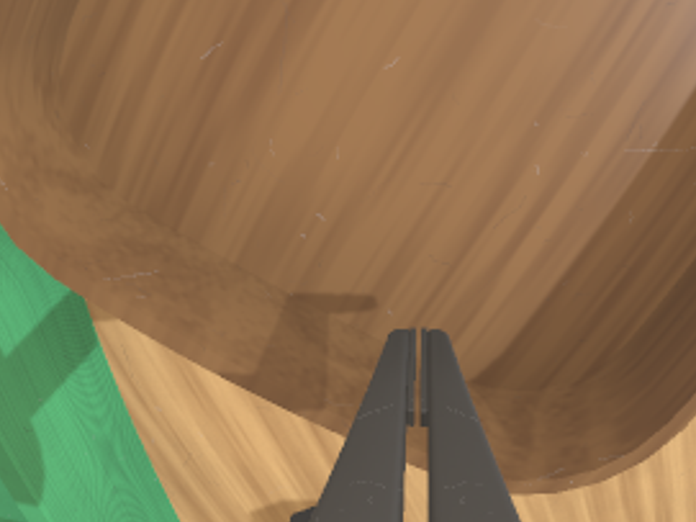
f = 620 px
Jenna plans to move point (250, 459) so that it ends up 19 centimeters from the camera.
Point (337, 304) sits 14.8 centimeters from the camera.
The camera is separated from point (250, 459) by 18.2 centimeters.
